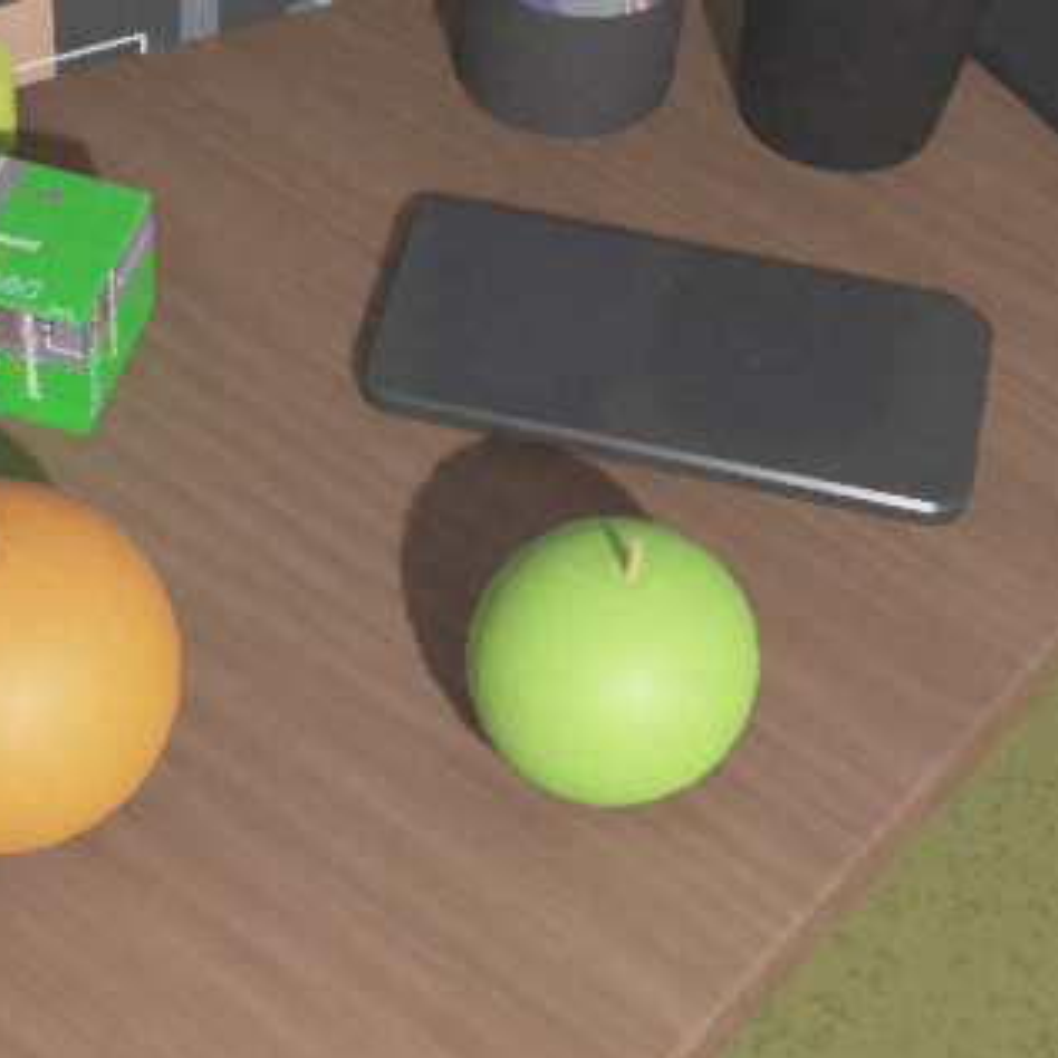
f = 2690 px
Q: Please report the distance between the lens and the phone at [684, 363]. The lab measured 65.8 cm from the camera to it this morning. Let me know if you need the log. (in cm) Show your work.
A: Depth ≈ 65.8 cm (from the question)
So the depth is 65.8 cm.
